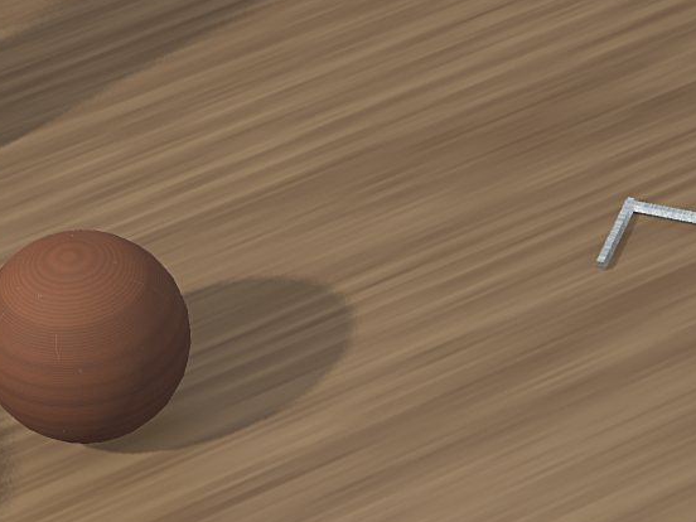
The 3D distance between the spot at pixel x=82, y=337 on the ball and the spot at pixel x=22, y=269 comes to 2.7 centimeters.
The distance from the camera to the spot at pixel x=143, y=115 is 97.1 centimeters.
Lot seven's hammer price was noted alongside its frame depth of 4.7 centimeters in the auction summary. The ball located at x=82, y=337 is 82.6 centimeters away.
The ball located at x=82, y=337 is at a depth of 82.6 centimeters.
